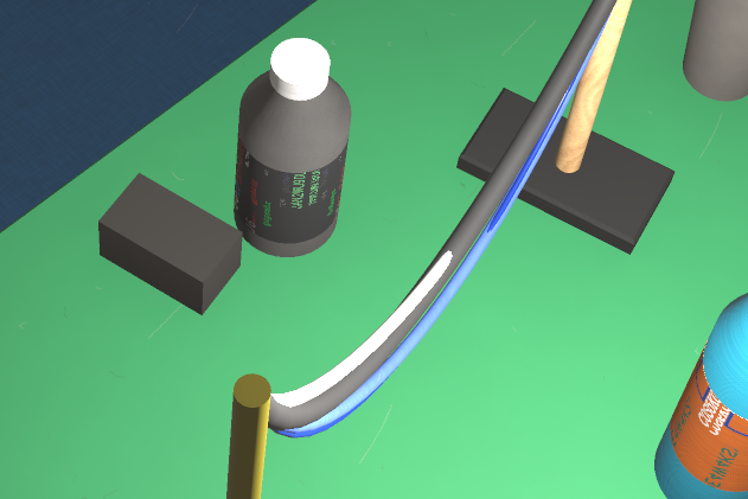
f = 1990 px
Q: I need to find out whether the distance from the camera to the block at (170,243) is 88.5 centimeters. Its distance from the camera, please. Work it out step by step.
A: True size ≈ 5.1 cm
Opposite edges: (146, 282), (192, 204)
Apparent size = √((192 - 146)² + (282 - 204)²) = 91 px
Depth = focal length × true size / apparent size = 1990 × 5.1 / 91 = 111.5 cm
